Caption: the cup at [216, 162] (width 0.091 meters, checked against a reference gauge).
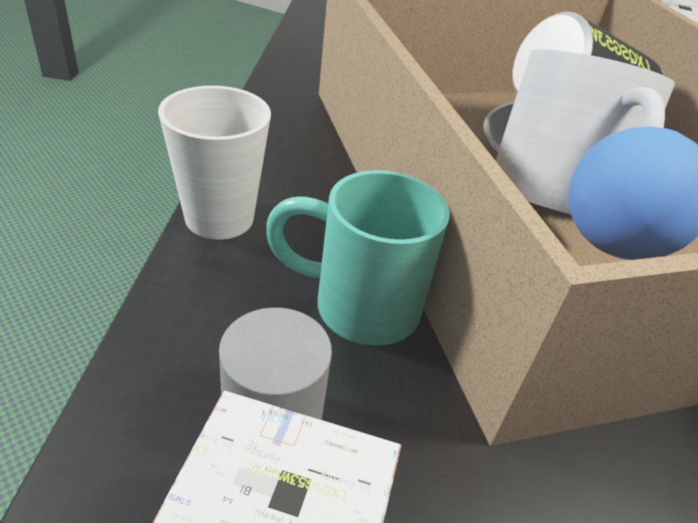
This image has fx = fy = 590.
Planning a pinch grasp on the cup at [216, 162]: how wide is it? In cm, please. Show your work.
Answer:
Real size ~ 9.1 cm (given)
There's nothing to calculate: the width is 9.1 cm.
